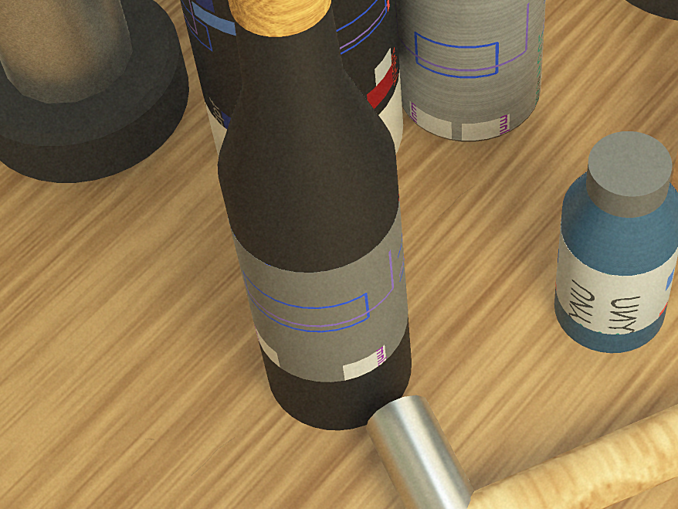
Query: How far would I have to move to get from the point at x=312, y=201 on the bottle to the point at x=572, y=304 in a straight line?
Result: 159 mm
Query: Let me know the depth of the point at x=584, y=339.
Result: 582 mm
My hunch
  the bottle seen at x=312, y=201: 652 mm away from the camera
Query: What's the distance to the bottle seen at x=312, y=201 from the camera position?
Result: 453 mm
